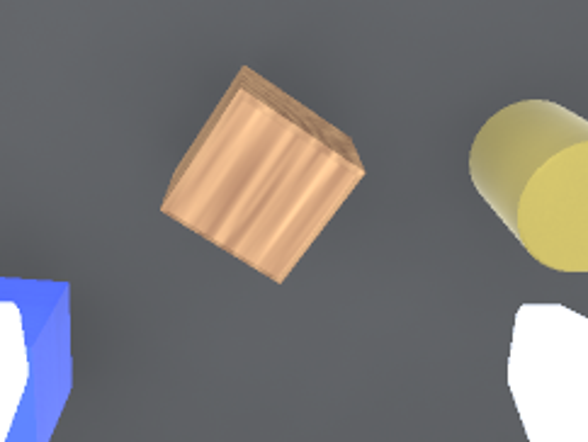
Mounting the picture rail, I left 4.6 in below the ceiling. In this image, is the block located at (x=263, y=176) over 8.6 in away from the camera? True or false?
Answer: false
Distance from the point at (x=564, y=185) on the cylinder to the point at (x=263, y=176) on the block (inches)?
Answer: 2.3 in
